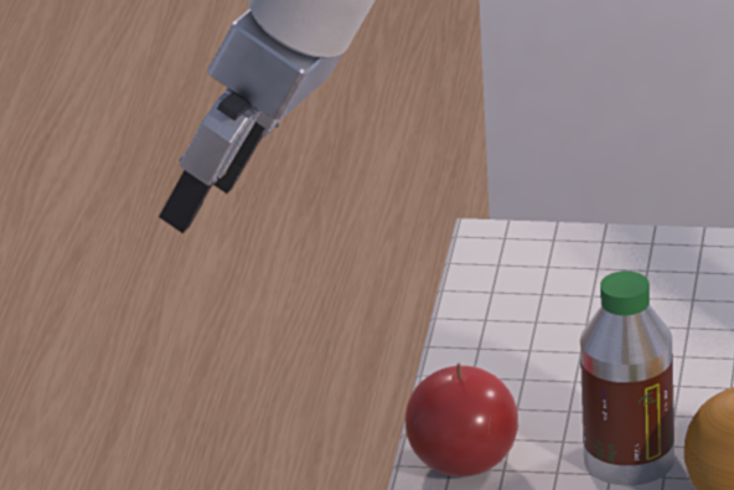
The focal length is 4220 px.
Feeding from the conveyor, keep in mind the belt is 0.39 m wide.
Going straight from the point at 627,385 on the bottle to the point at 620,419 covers 0.03 m.
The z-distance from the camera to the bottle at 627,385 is 2.56 m.
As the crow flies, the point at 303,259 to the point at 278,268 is 0.03 m.
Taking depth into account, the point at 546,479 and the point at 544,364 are 0.13 m apart.
